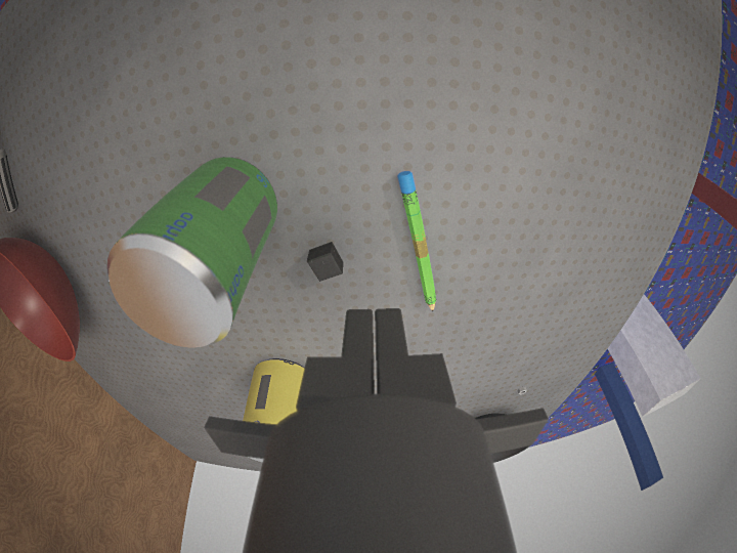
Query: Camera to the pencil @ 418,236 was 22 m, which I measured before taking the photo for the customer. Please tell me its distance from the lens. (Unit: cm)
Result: It looks closer to 21.9 cm, so I'd double-check that 22 m.
